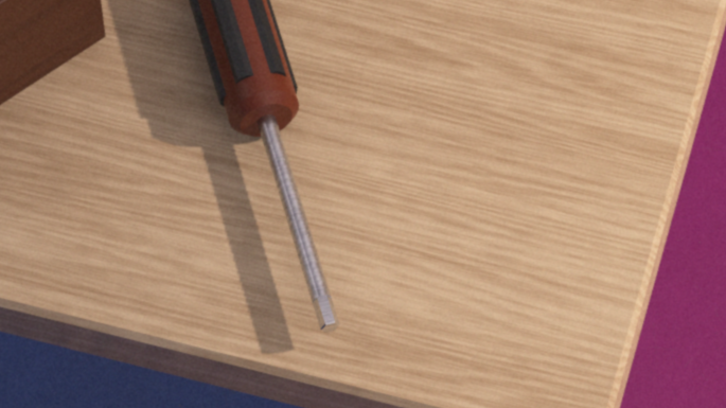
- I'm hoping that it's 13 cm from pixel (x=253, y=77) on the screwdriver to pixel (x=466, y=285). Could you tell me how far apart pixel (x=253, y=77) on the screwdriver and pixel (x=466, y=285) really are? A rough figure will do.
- about 9 cm
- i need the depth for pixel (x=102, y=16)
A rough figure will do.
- about 95 cm
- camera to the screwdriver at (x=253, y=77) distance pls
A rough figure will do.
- about 92 cm
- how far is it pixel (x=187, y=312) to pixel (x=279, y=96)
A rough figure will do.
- about 8 cm
